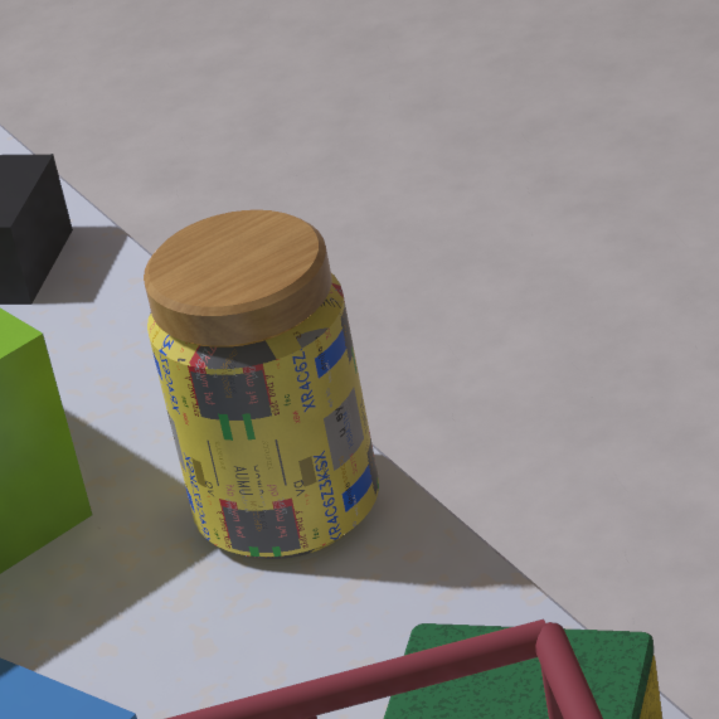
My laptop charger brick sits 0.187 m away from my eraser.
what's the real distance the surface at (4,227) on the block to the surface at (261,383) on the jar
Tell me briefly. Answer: Roughly 0.209 m in a straight line.
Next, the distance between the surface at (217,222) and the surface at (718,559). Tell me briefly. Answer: roughly 1.171 m
